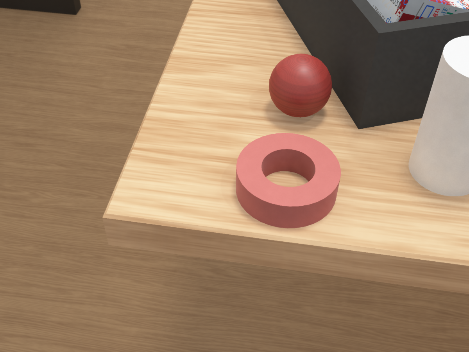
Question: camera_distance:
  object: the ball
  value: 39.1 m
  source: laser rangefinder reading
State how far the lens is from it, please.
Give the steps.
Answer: 39.1 m can't be right, so I'll go by the picture.
Actual size ≈ 4.2 cm
Edges: (269, 85), (332, 85)
Apparent size = 332 − 269 = 63 px
Focal length ≈ 590 px
Depth = focal length × actual size ÷ apparent size = 590 × 4.2 ÷ 63 = 39.3 cm
